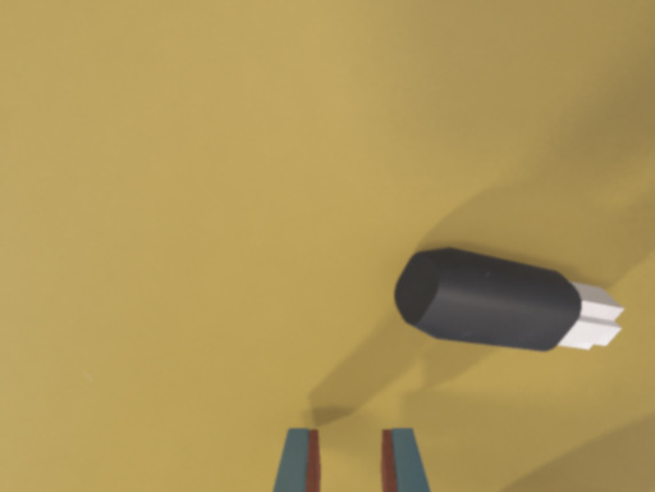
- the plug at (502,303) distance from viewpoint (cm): 8.3
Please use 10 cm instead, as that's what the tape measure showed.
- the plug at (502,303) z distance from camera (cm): 10
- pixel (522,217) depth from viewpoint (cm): 11
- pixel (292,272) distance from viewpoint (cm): 10.2
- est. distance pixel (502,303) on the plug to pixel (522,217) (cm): 2.3
